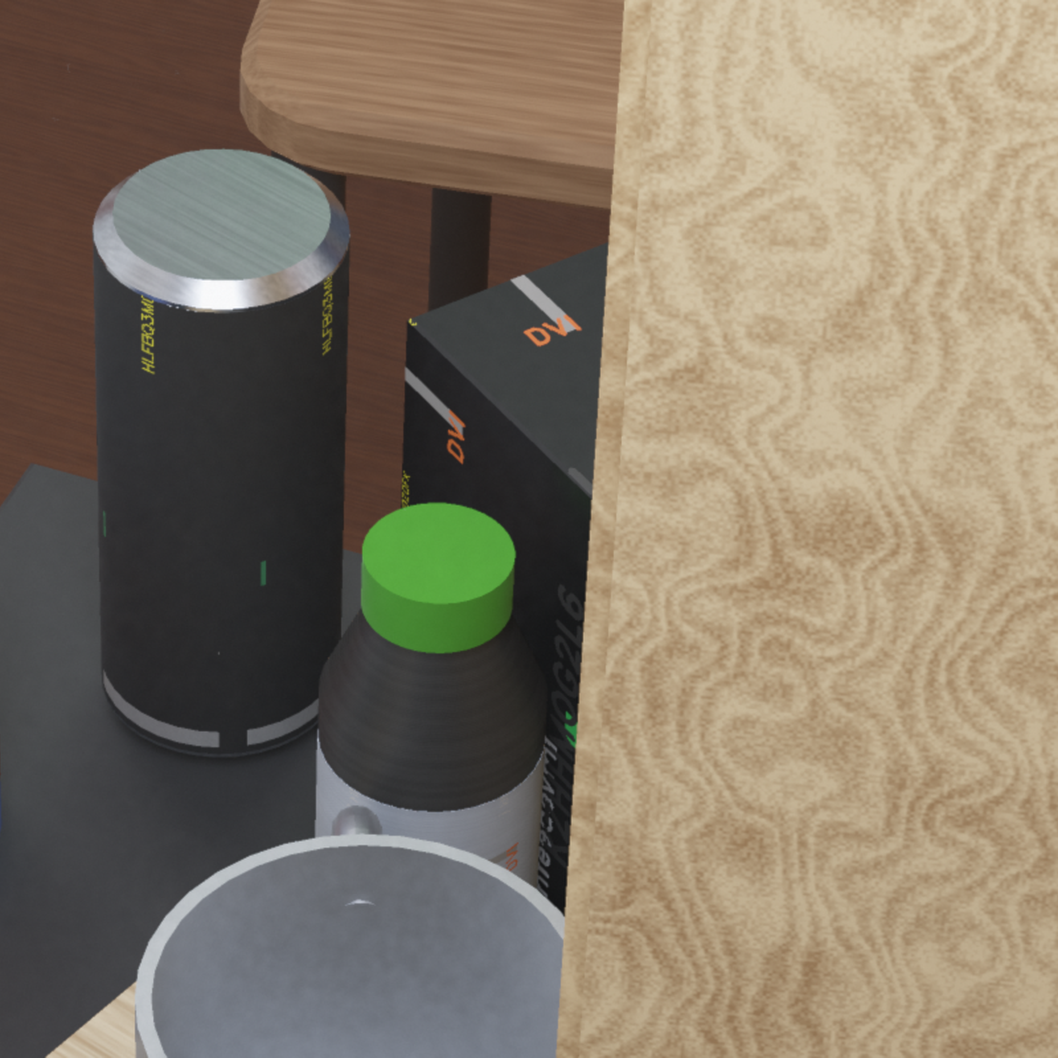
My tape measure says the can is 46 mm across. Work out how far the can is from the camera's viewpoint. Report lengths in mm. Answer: That's 924 mm.
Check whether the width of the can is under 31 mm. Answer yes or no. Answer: no
